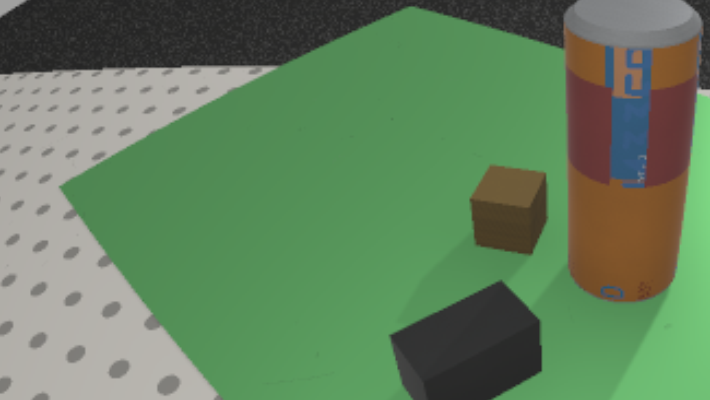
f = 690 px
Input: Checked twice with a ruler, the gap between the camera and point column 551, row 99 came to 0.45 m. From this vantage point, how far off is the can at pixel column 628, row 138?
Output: approx. 0.238 m
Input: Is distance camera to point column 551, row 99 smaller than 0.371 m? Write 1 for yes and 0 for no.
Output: 0
